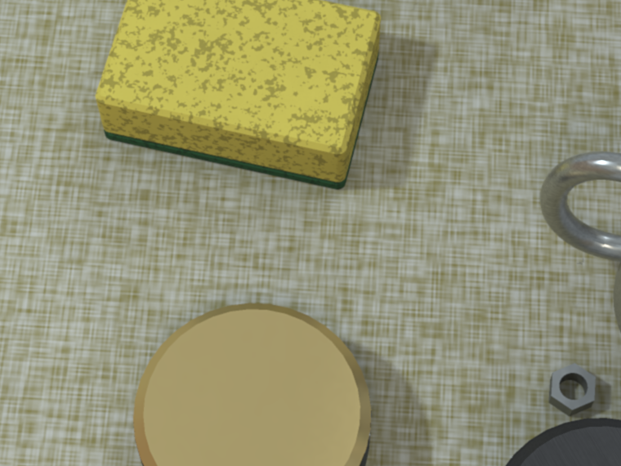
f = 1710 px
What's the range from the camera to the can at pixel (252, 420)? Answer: 60.6 centimeters
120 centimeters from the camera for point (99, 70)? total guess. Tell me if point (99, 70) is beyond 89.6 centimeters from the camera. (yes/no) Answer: No
